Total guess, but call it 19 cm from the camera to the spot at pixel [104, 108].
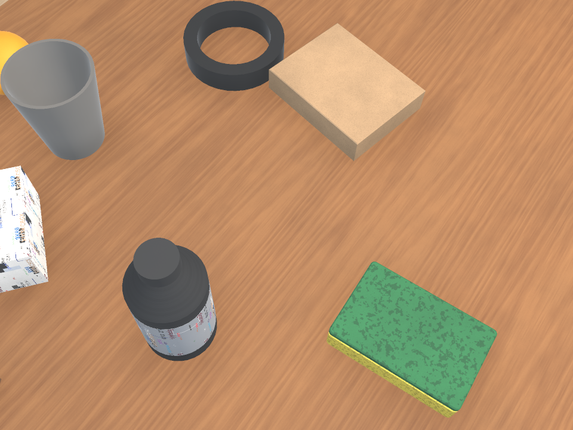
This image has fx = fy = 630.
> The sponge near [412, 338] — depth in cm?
49.2
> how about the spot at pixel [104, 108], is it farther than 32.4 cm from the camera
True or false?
true
